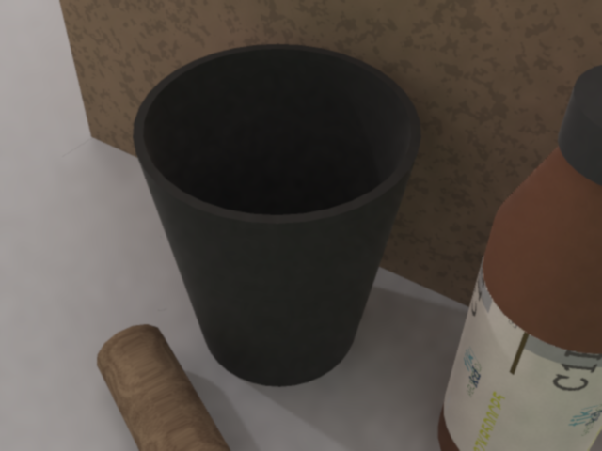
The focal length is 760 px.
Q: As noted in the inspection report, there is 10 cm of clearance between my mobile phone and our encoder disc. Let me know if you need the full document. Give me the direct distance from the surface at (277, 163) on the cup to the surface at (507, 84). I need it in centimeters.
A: 9
